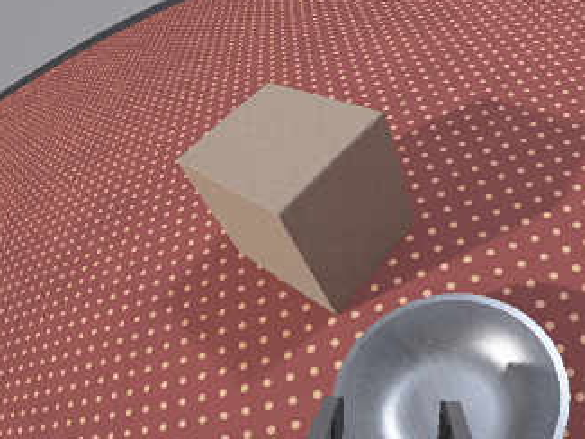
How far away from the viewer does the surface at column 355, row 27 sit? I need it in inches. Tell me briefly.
Maybe 16.2 in.

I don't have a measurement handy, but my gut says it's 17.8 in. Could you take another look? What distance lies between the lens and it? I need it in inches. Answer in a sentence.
The camera is 16.2 in from the surface at column 355, row 27.

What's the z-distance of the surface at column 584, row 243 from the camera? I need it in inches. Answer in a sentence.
The camera is 7.5 in from the surface at column 584, row 243.

